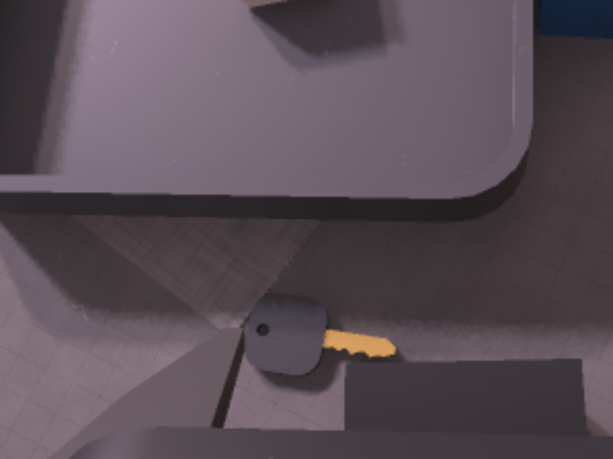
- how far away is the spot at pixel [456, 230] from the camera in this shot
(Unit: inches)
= 10
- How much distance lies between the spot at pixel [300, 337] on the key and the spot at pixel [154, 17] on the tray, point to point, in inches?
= 5
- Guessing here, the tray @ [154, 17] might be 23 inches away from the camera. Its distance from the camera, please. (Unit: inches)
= 12
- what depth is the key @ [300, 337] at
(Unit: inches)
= 10
